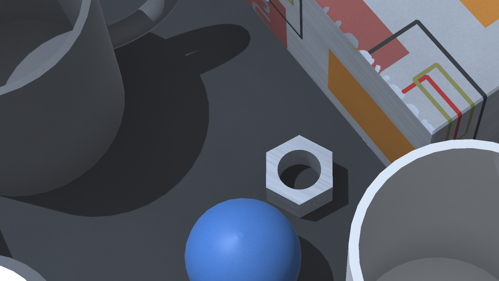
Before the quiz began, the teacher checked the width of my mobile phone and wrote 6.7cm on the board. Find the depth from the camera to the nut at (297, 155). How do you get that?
Real span ≈ 2.5 cm
Edges: (266, 176), (332, 176)
Apparent span = 332 − 266 = 66 px
Focal length ≈ 1210 px
Depth = focal length × real span ÷ apparent span = 1210 × 2.5 ÷ 66 = 45.8 cm
